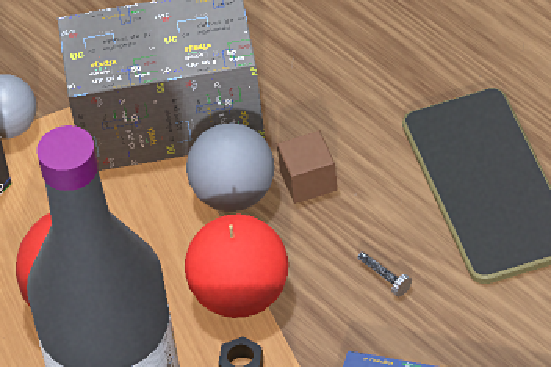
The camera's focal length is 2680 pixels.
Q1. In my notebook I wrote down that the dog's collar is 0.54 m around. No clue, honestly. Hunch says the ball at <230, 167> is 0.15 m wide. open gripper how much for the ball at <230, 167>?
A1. 0.05 m

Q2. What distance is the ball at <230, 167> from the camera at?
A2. 1.7 m

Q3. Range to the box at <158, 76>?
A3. 1.71 m

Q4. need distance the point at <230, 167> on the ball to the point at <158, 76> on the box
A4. 0.08 m

